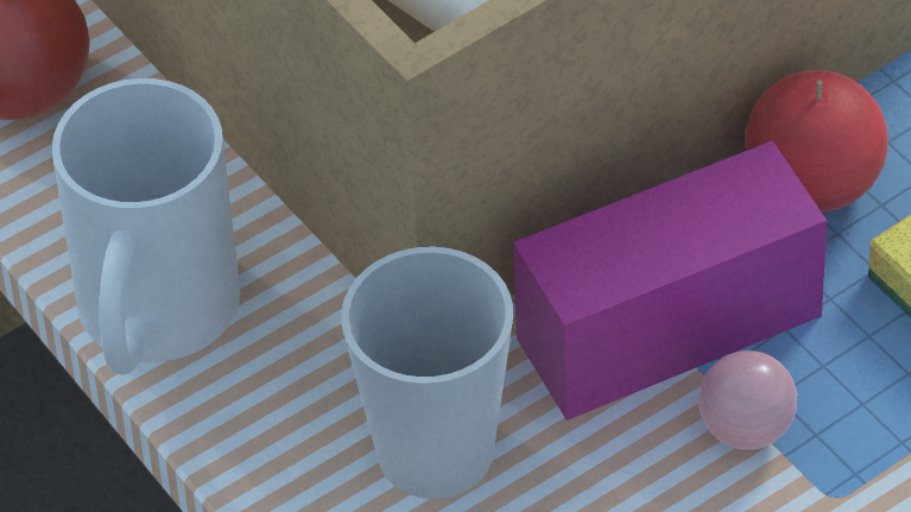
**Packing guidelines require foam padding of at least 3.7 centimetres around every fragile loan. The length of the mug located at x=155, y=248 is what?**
~12 centimetres

